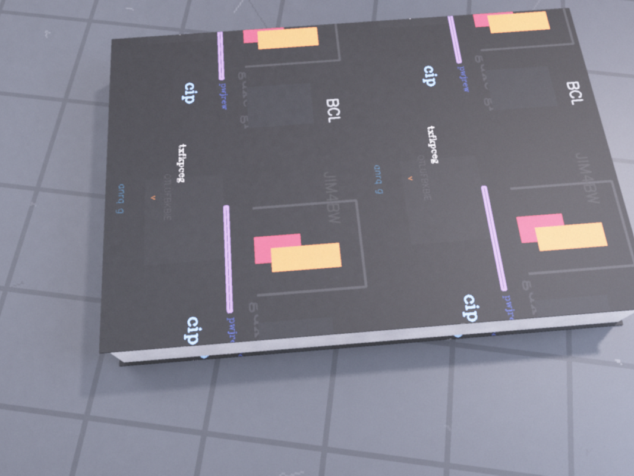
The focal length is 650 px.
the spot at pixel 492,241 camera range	27 cm
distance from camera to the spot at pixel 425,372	27.9 cm
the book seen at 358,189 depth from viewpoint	27.9 cm
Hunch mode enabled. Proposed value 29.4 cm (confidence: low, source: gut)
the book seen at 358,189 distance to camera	27.9 cm
